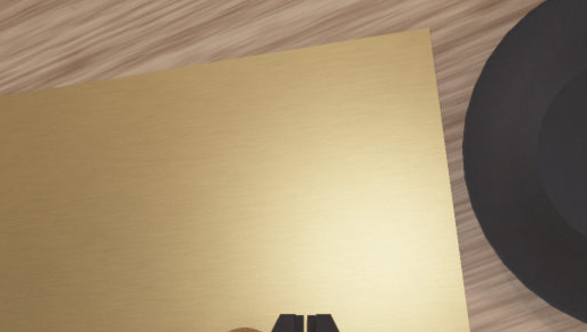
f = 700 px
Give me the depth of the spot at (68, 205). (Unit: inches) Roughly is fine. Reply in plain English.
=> The camera sees the spot at (68, 205) at a depth of 17 inches.
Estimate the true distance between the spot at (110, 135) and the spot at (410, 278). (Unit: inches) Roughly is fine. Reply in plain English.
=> A straight line from the spot at (110, 135) to the spot at (410, 278) would be 8 inches long.
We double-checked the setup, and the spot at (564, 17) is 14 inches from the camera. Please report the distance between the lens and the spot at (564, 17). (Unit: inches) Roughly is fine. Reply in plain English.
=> Relative to the camera, the spot at (564, 17) sits at a depth of 14 inches.
